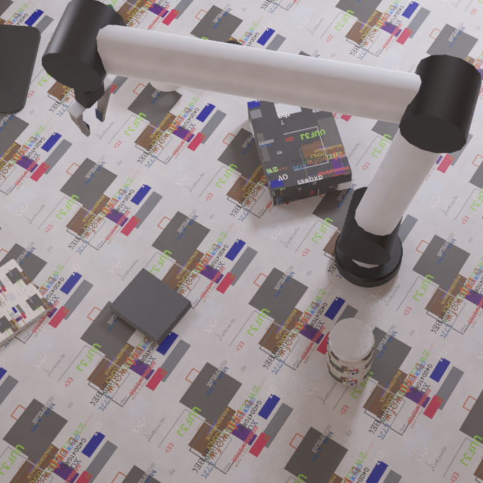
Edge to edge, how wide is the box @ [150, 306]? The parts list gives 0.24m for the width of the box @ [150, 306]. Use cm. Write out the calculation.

Actual size = 24.0 cm (from the question)
Answer: 24.0 cm
